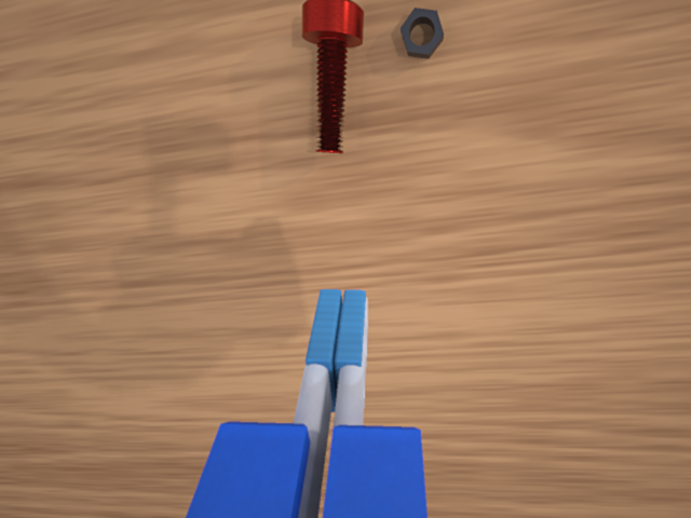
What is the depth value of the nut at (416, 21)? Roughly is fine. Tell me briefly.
About 0.18 m.
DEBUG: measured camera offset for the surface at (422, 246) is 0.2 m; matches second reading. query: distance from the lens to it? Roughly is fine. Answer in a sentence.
That's 0.2 m.
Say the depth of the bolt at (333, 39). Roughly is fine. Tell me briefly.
0.16 m.
